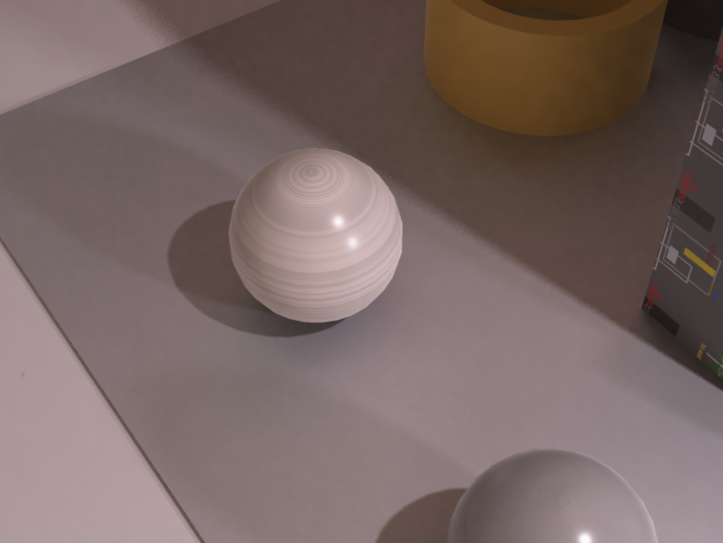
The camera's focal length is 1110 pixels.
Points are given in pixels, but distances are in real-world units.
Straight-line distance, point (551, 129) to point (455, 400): 13.3 centimetres.
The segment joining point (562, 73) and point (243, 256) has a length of 14.7 centimetres.
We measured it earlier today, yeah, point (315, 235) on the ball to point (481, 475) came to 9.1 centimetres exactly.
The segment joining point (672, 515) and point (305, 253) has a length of 13.4 centimetres.
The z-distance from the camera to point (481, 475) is 29 centimetres.
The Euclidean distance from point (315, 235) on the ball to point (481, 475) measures 9.1 centimetres.
